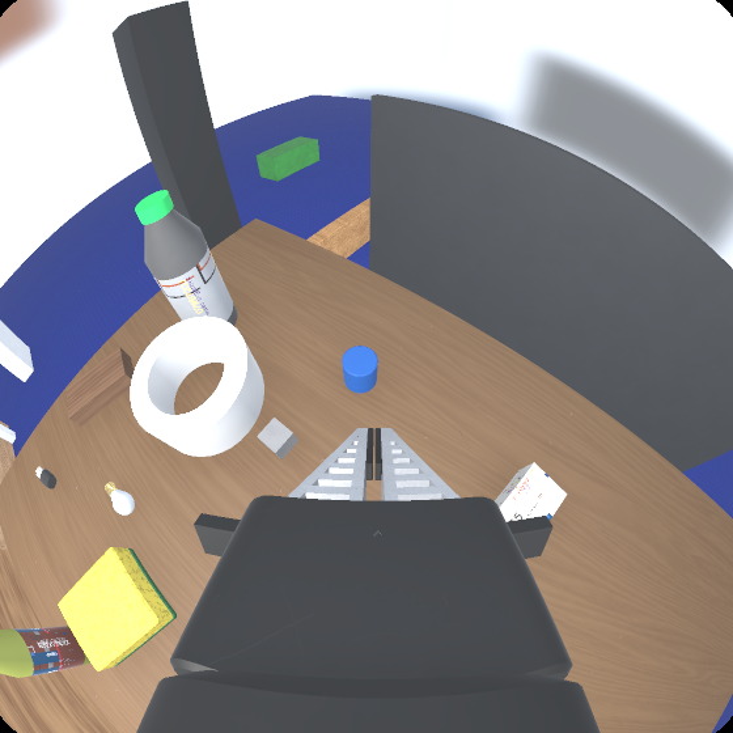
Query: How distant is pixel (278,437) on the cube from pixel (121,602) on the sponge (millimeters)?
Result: 200
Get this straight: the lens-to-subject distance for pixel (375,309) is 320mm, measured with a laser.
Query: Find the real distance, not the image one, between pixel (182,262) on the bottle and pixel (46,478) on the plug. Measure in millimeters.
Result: 285
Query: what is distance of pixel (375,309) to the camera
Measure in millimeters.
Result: 320
